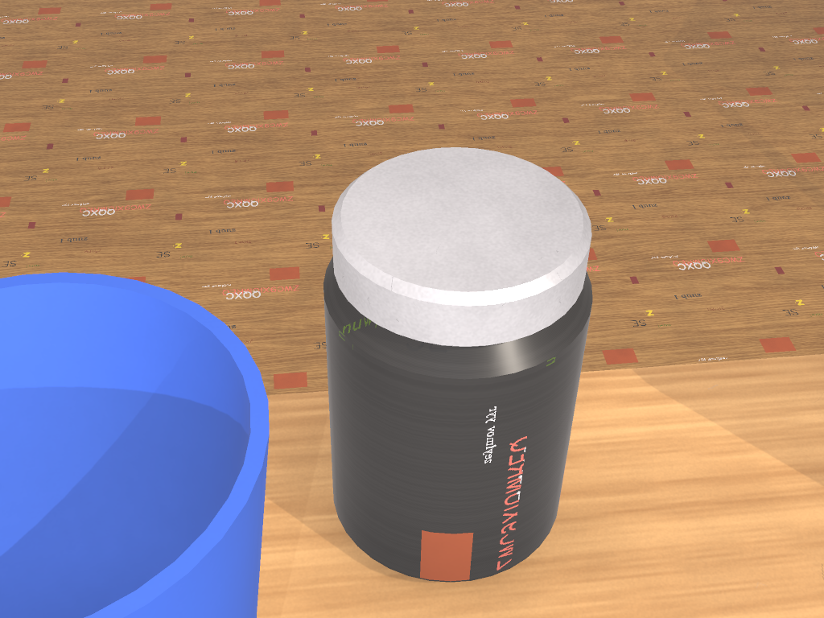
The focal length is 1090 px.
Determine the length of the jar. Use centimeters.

10.7 centimeters

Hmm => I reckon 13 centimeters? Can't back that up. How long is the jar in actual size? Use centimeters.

10.7 centimeters

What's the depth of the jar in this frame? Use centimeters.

22.8 centimeters

